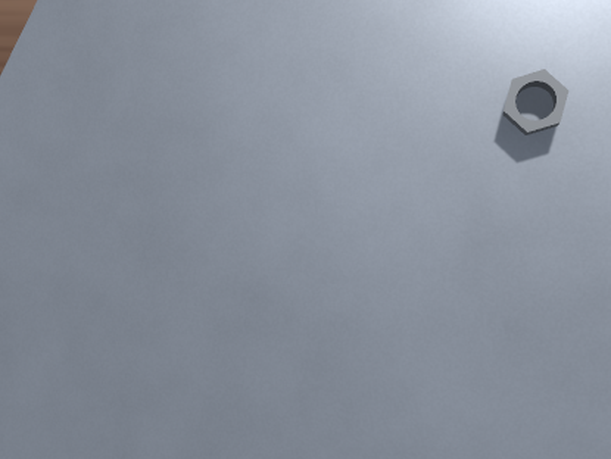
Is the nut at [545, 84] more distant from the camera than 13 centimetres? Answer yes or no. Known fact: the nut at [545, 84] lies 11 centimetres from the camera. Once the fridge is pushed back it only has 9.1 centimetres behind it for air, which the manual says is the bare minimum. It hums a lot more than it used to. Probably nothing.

no

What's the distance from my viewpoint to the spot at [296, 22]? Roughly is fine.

13 centimetres.

